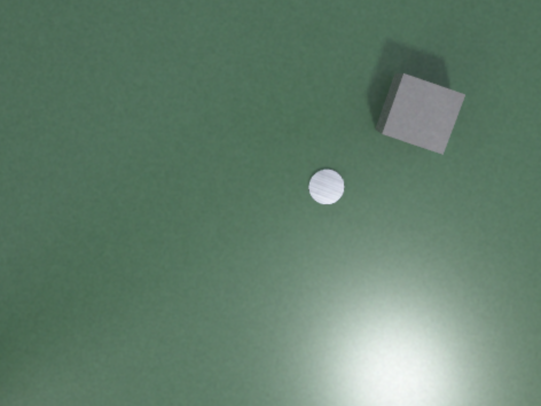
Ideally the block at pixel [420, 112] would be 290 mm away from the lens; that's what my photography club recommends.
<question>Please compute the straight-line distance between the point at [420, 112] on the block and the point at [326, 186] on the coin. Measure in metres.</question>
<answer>0.066 m.</answer>
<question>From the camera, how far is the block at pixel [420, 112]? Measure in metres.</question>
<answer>0.323 m.</answer>
